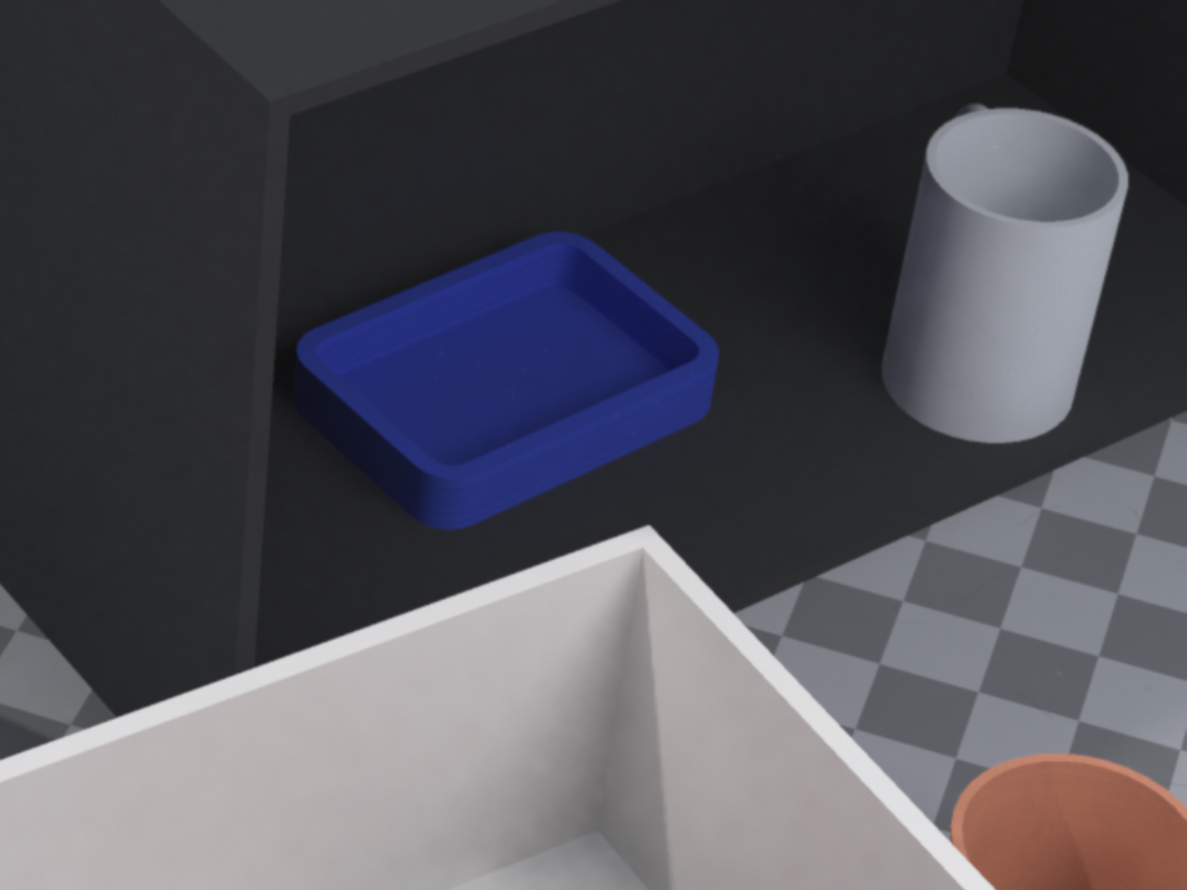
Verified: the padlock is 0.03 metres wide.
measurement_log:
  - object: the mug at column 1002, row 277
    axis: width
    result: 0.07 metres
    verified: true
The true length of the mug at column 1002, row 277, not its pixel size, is 0.12 metres.
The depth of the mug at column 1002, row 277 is 1.3 metres.
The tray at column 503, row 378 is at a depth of 1.36 metres.
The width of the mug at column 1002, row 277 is 0.07 metres.
